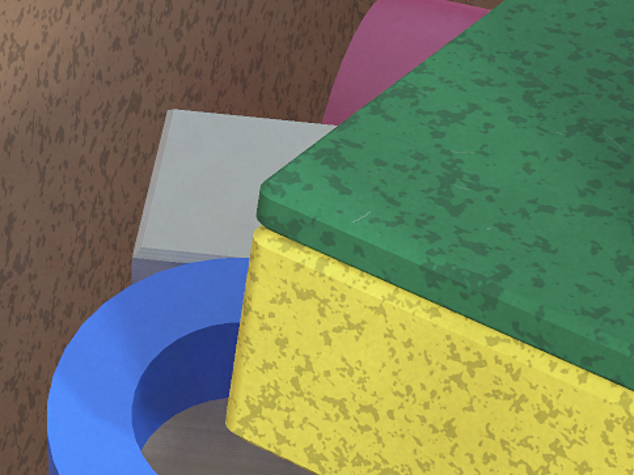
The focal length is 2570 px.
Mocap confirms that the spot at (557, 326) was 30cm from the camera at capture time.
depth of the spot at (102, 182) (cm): 52
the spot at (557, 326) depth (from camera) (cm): 30
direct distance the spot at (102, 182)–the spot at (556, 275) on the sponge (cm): 22
